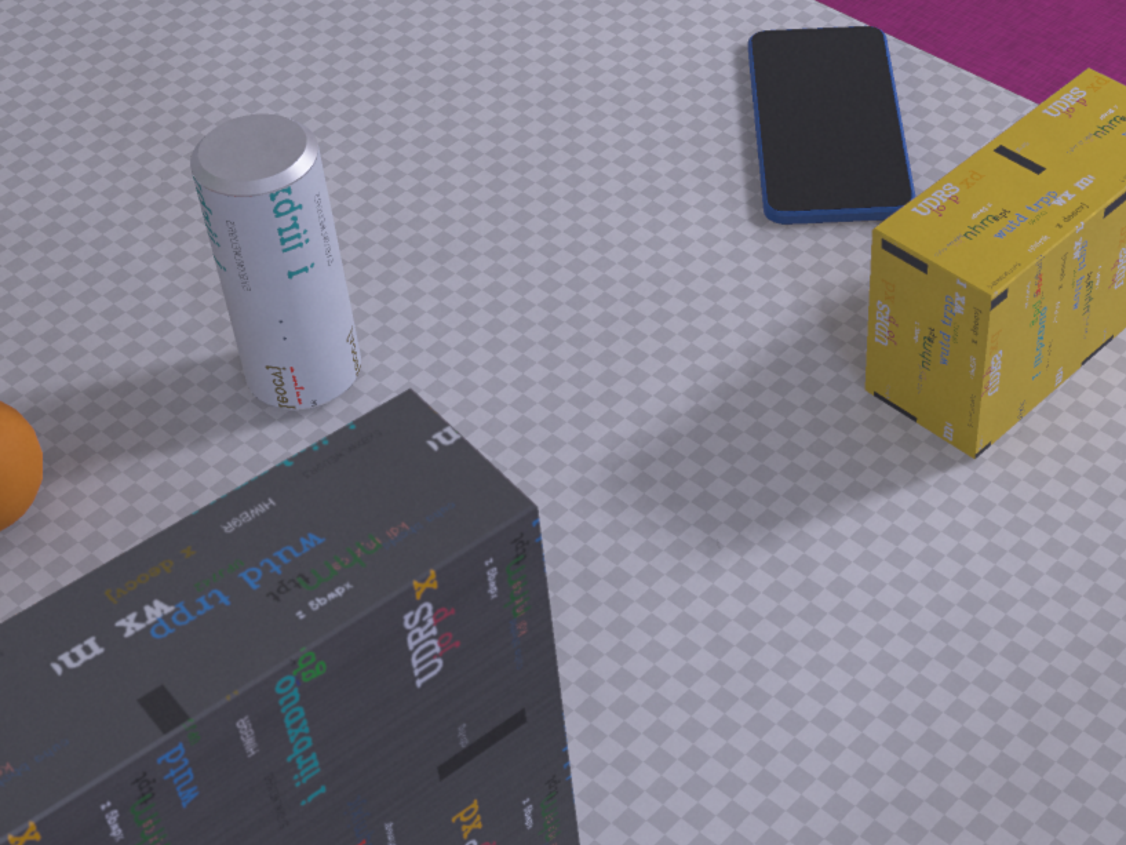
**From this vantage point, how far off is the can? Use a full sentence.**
The can has a depth from the camera of 0.844 m.

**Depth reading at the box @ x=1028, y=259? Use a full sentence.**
The distance between the lens and the box @ x=1028, y=259 is 0.826 m.

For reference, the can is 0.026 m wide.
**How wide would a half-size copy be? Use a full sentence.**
It works out to 0.013 m.

